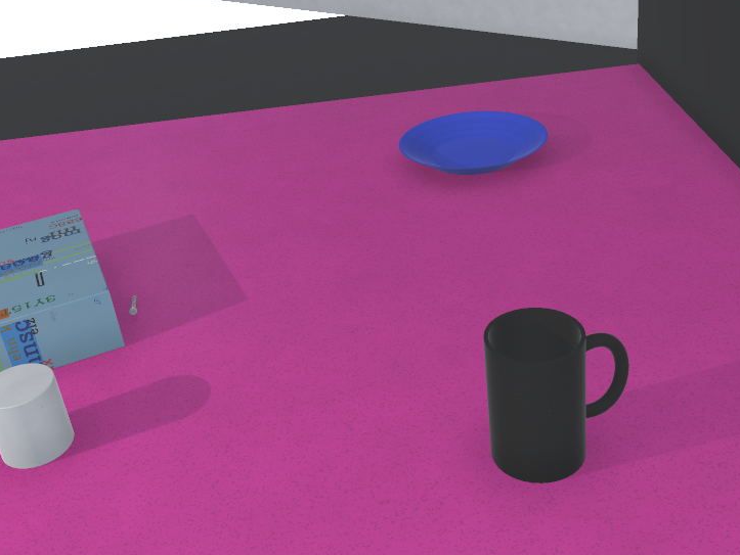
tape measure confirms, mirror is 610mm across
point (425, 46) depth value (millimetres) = 4498
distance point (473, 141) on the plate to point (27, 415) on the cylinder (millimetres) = 677
